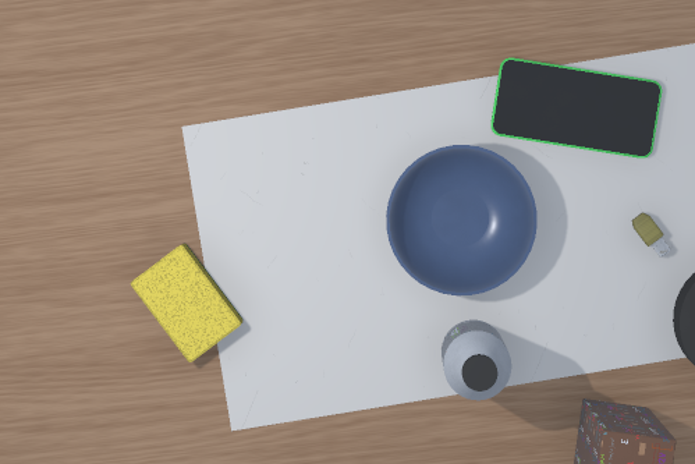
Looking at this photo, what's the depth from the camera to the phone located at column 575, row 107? Roughly 2.01 meters.
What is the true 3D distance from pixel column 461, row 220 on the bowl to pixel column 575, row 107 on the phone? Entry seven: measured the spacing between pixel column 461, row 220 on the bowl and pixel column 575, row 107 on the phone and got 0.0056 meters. Roughly 0.15 meters. The 0.0056 meters figure must have the wrong number or unit.
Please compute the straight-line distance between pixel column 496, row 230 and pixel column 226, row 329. Approximately 0.26 meters.
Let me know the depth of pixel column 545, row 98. I'd say 2.01 meters.
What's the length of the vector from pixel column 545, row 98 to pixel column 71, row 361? About 0.5 meters apart.
